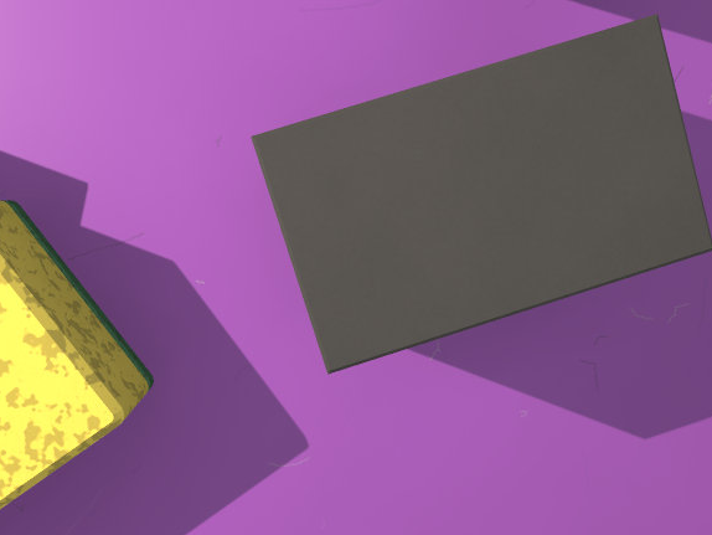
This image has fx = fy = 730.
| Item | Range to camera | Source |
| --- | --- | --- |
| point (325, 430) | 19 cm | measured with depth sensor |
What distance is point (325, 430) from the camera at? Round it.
19 cm
